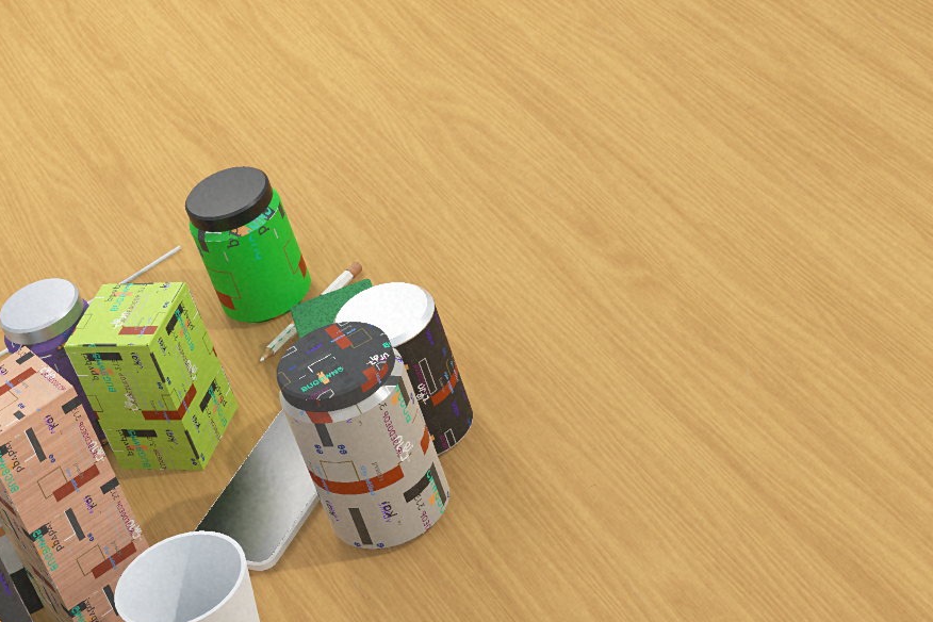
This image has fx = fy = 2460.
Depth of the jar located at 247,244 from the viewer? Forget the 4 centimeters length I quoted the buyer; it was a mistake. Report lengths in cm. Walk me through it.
True size ≈ 12.2 cm
Edge pixels: (217, 172), (277, 316)
Size in pixels = sqrt((277 - 217)^2 + (316 - 172)^2) = 156 px
Distance = focal length * true size / size in pixels = 2460 * 12.2 / 156 = 192.4 cm
